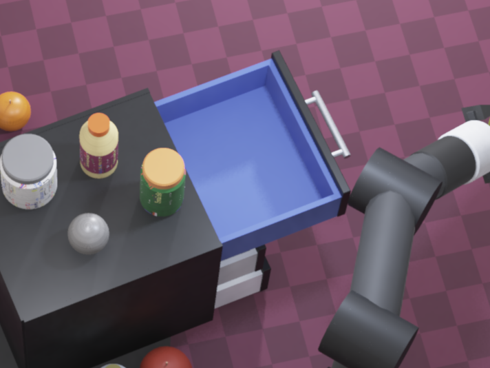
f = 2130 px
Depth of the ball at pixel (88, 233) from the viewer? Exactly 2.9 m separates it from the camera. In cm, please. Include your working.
Distance from the camera = 290.0 cm, as given
No estimate is needed, so the answer is 290.0 cm.
